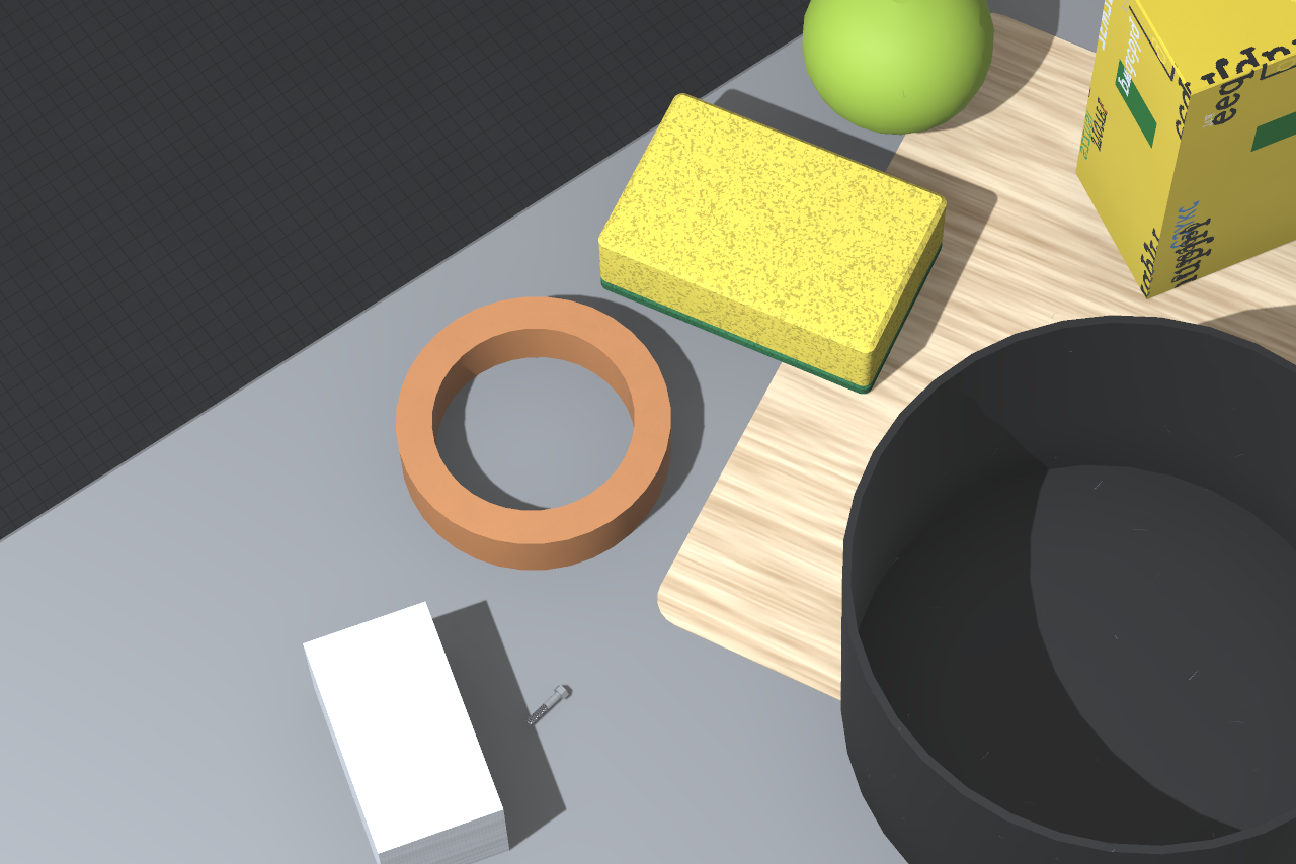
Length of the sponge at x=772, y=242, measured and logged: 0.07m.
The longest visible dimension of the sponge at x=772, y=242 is 0.07m.
